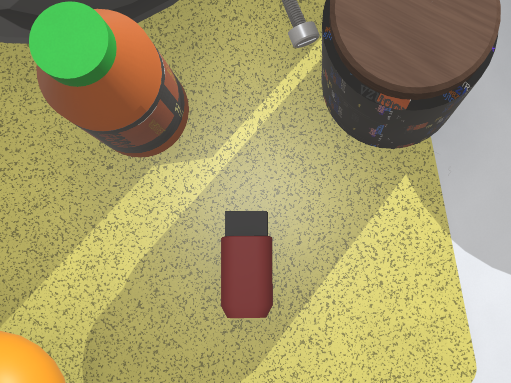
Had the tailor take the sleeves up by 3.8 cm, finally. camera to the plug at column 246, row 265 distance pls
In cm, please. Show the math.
Real size ≈ 2.6 cm
Endpoints: (221, 264), (272, 264)
Size in pixels = 272 - 221 = 51 px
Focal length ≈ 840 px
Depth = focal length · real size / size in pixels = 840 · 2.6 / 51 = 42.8 cm
